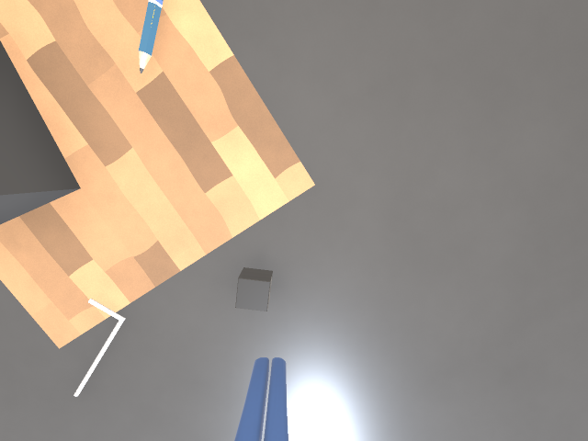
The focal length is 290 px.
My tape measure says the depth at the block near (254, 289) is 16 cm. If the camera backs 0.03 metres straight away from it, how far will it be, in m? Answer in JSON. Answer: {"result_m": 0.19}
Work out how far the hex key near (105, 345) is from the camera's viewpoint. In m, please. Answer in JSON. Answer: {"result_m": 0.182}
